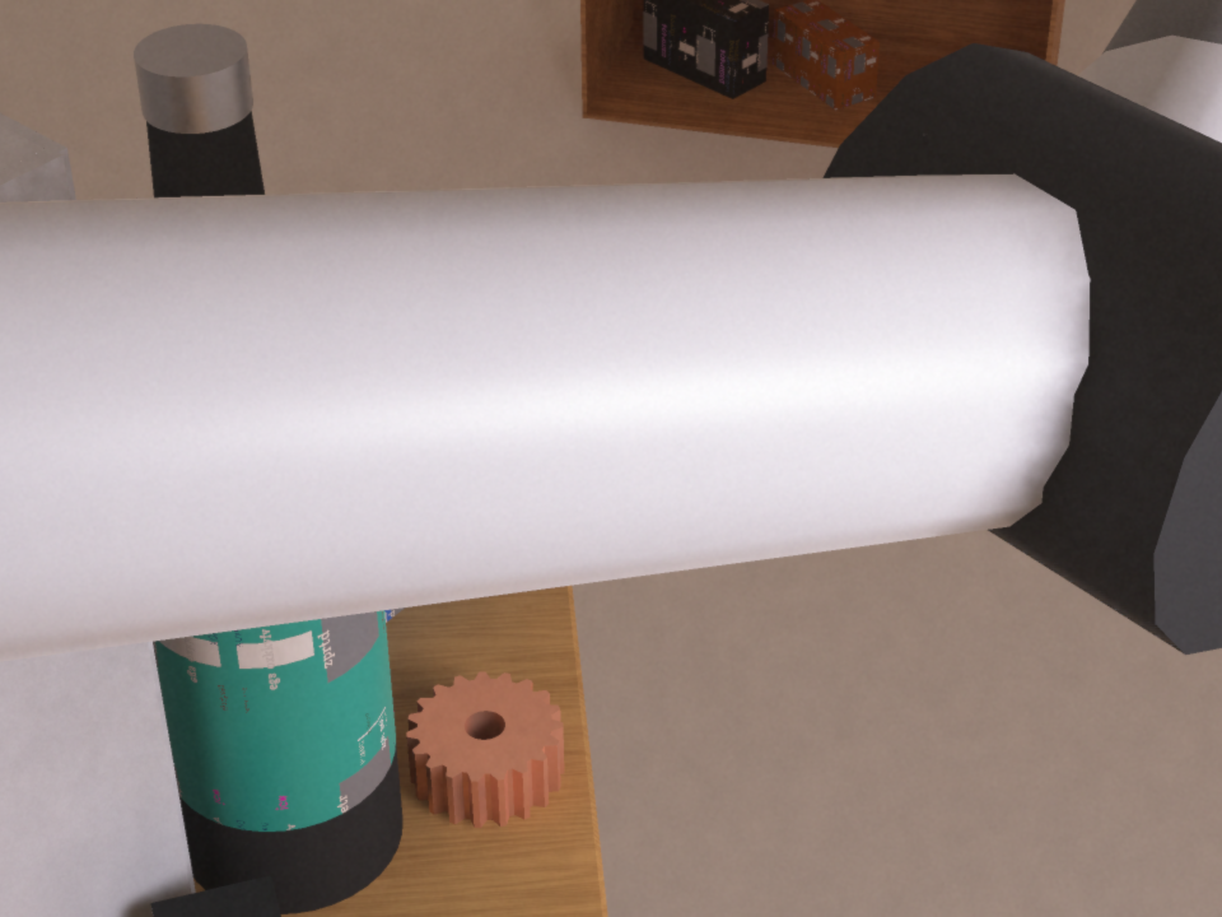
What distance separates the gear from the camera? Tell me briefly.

About 806 mm from the camera.

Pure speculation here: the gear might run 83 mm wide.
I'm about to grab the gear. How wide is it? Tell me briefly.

Around 53 mm across.

